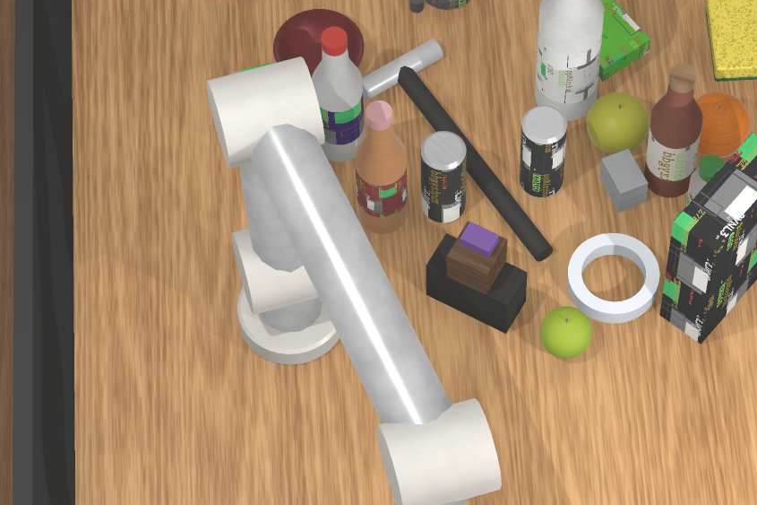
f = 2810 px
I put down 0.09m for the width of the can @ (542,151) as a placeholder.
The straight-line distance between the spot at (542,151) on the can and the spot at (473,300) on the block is 0.19m.
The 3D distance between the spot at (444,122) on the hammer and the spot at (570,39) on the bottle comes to 0.22m.
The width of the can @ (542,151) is 0.05m.
